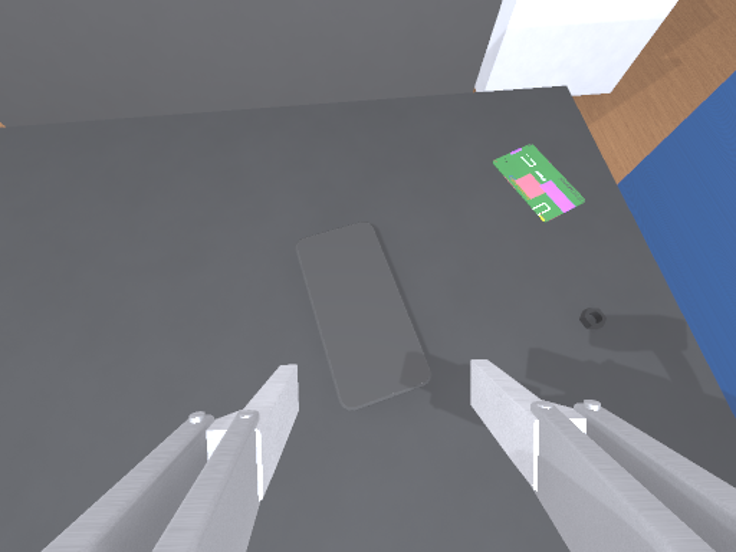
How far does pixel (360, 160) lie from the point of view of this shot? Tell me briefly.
Roughly 36.4 cm.

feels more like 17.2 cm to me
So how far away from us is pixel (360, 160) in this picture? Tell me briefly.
Roughly 36.4 cm.

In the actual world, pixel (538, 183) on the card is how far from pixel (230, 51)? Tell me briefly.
About 54.6 cm.

